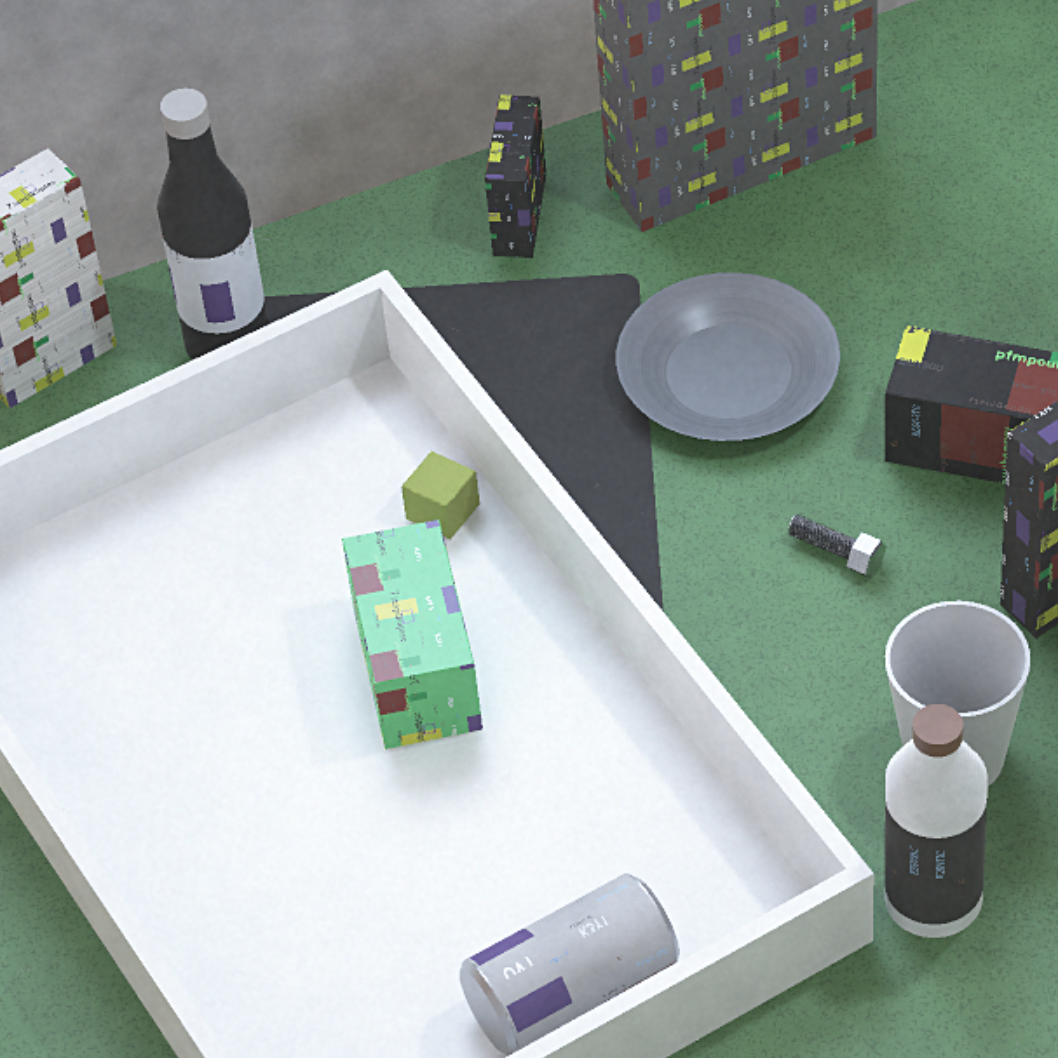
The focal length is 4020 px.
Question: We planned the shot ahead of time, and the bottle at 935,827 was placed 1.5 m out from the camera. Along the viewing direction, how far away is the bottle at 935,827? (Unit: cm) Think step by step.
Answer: Depth ~ 150.0 cm, as given
Answer: 150.0 cm
